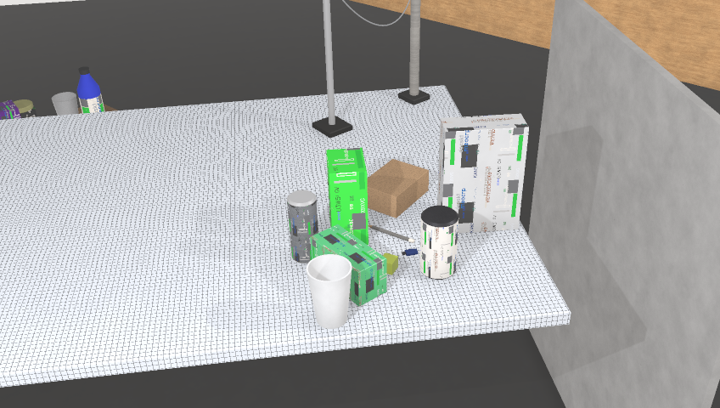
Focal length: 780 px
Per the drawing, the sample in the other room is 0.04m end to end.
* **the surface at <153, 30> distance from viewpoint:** 4.97m
